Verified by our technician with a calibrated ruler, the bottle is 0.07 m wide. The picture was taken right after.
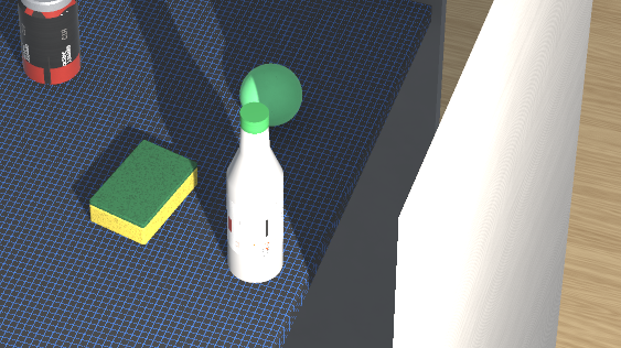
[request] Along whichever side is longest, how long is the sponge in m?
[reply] ~0.14 m
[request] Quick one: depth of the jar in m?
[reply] ~3.92 m
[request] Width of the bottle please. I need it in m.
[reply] 0.07 m
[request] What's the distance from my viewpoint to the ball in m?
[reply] ~3.89 m
